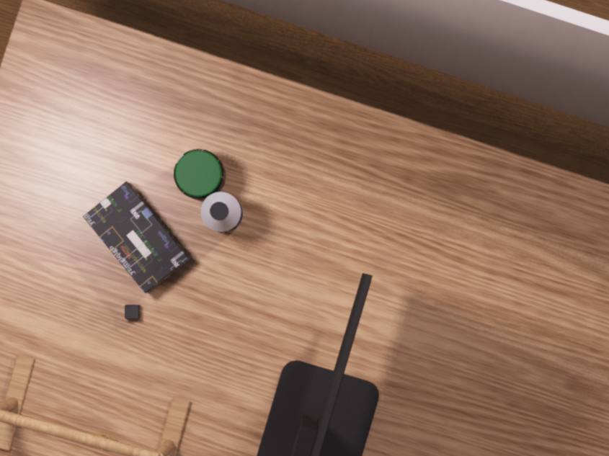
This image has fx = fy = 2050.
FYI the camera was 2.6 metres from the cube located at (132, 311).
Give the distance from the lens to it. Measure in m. 2.6 metres
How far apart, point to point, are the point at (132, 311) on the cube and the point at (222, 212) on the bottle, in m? ~0.21 metres
